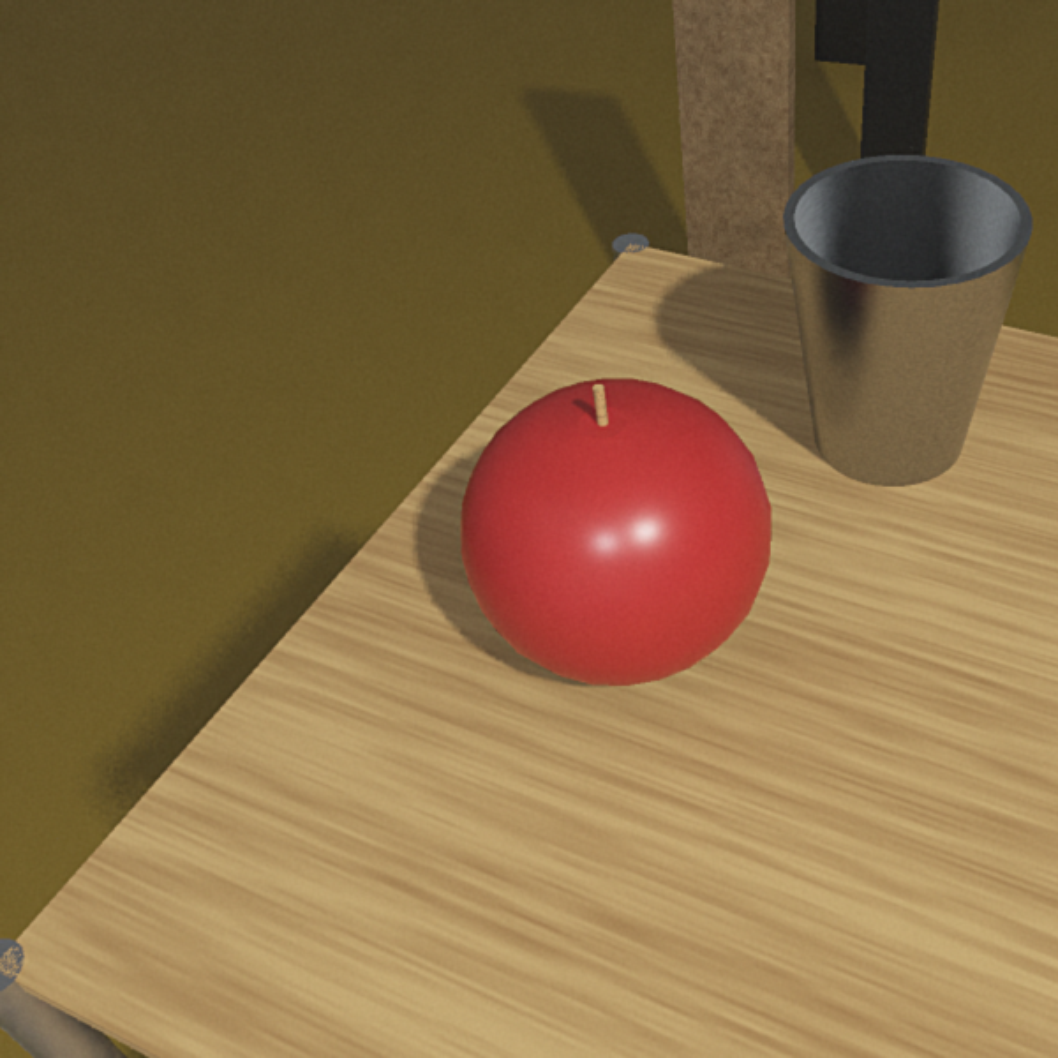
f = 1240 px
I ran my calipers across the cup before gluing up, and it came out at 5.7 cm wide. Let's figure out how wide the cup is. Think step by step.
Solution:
Physical size: about 5.7 cm (as stated)
So the width is 5.7 cm.
